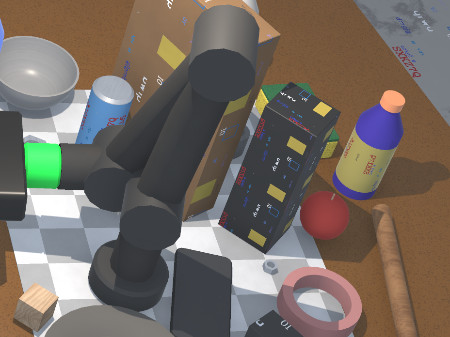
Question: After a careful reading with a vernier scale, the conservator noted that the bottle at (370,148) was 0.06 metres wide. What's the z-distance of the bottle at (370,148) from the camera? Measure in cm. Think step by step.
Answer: Real span = 6.0 cm (your figure)
Endpoints: (351, 134), (393, 154)
Apparent span = √((393 - 351)² + (154 - 134)²) = 47 px
Focal length ≈ 1570 px
Depth = focal length · real span / apparent span = 1570 · 6.0 / 47 = 200.4 cm
